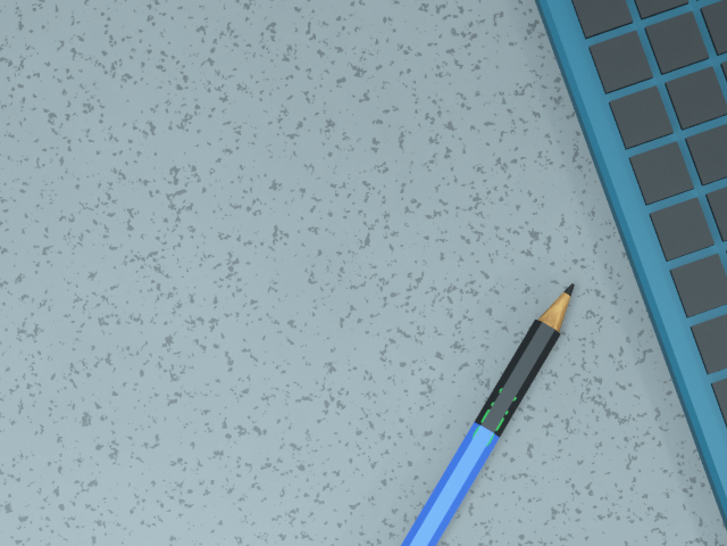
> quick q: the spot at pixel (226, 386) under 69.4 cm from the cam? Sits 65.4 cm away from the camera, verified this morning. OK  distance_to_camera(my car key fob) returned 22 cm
yes
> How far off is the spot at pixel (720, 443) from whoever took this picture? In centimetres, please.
63.8
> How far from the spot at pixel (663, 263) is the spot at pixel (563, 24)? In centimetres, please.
7.3
